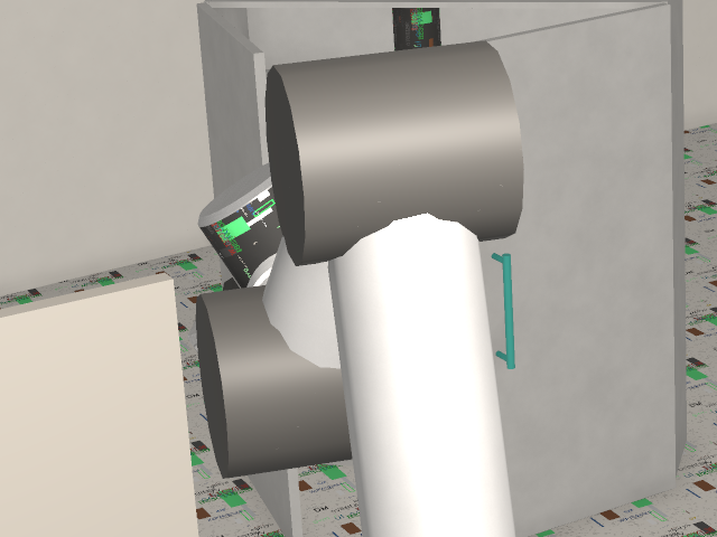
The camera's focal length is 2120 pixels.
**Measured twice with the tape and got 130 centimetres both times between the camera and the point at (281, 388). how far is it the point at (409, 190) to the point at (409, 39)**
257.1 centimetres.

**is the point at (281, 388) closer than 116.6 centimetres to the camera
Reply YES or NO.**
NO.

